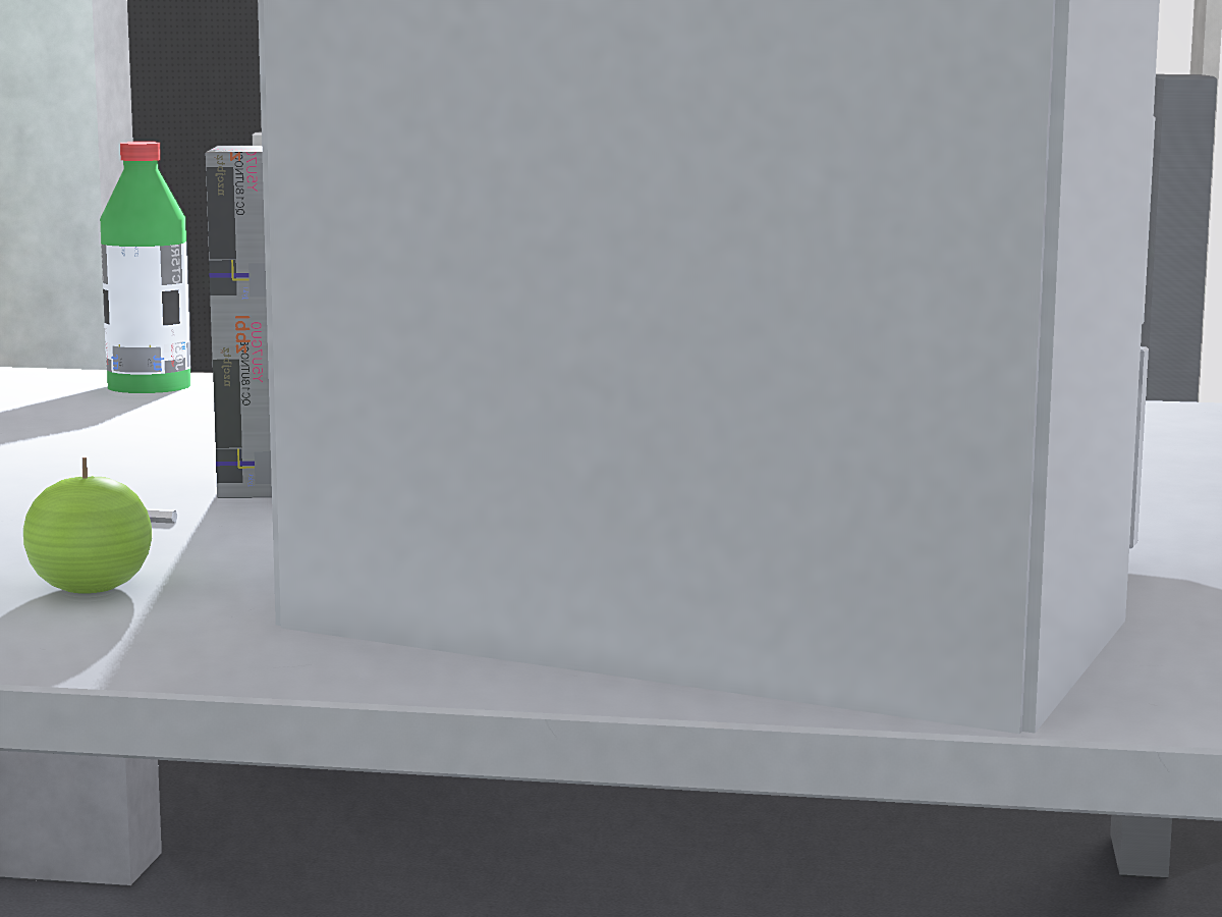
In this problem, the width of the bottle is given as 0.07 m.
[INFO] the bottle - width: 0.07 m
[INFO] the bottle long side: 0.21 m
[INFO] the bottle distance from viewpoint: 1.75 m
